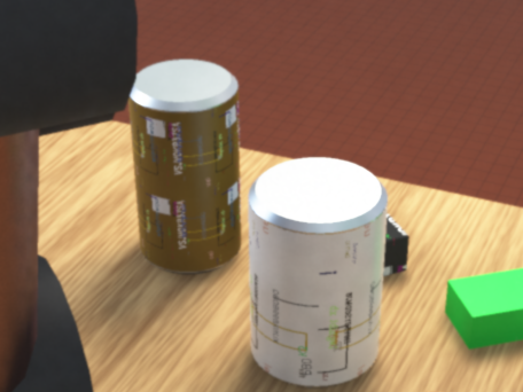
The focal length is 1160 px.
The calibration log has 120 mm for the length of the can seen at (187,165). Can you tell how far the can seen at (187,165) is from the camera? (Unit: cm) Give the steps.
Actual span ~ 12.0 cm, as given
Endpoints: (182, 60), (187, 273)
Span in pixels = sqrt((187 - 182)**2 + (273 - 60)**2) = 213 px
Distance = focal length * actual span / span in pixels = 1160 * 12.0 / 213 = 65.4 cm
